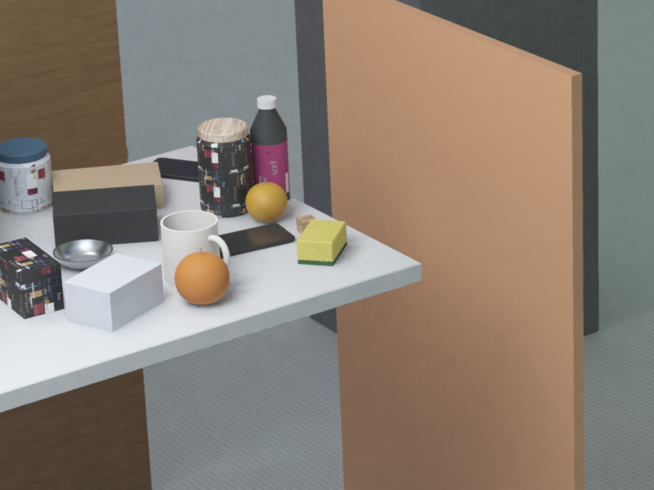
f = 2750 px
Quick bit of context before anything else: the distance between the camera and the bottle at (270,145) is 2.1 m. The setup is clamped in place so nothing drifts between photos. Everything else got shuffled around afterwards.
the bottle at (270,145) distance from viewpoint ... 2.1 m.
